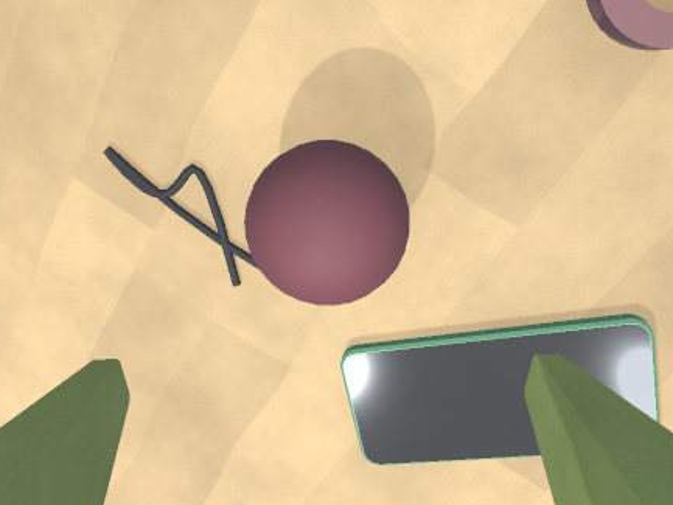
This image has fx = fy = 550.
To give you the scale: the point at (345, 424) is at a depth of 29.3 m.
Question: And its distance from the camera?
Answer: It looks closer to 29.3 centimeters, so I'd double-check that 29.3 m.

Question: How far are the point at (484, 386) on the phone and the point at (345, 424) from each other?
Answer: About 7.8 centimeters

